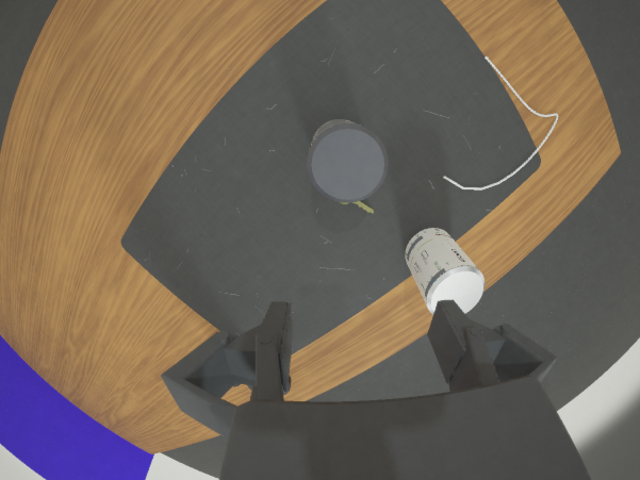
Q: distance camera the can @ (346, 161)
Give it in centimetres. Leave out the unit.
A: 21.7
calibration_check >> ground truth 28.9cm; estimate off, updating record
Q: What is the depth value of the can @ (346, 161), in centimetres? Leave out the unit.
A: 28.9
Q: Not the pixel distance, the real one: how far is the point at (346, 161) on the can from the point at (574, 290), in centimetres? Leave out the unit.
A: 306.9
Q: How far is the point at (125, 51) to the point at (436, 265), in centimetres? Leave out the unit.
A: 65
